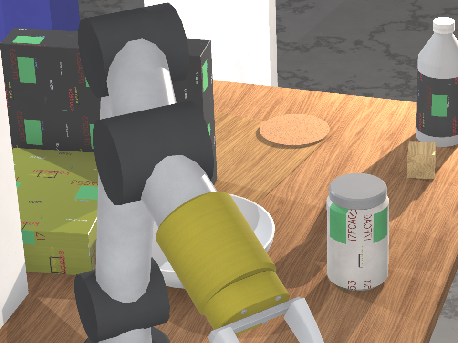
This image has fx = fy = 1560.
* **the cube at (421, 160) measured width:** 0.04 m
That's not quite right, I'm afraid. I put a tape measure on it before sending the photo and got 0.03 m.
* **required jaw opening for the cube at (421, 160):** 0.03 m
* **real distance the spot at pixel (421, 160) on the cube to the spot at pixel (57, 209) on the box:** 0.4 m
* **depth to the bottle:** 1.74 m
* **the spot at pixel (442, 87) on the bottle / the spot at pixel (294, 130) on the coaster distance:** 0.18 m
